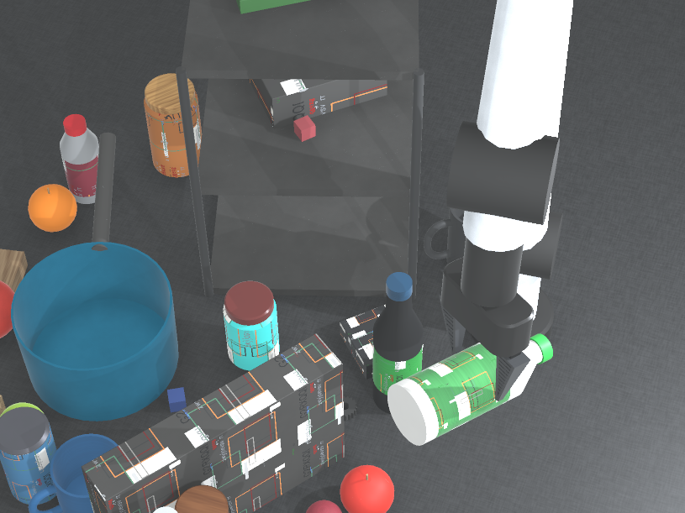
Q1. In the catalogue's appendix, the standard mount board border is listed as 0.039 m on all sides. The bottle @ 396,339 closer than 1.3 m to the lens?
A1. no

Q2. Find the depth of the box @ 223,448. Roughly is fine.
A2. 1.7 m

